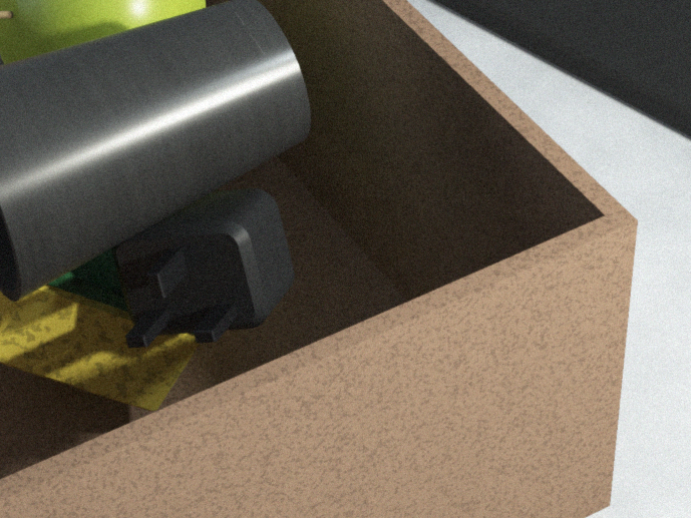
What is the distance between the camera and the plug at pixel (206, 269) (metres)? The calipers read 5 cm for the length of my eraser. 0.677 meters.
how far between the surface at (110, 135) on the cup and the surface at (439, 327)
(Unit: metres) Somewhere around 0.106 meters.
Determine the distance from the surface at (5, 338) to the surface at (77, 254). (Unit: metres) That's roughly 0.066 meters.
